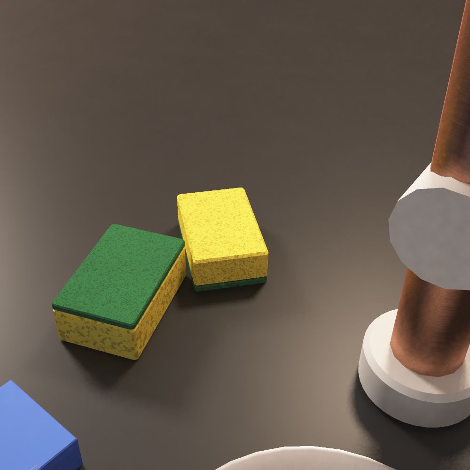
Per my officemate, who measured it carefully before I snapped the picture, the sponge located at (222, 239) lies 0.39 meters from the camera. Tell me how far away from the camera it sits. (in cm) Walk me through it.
Depth = 39.0 cm, as given
Answer: 39.0 cm
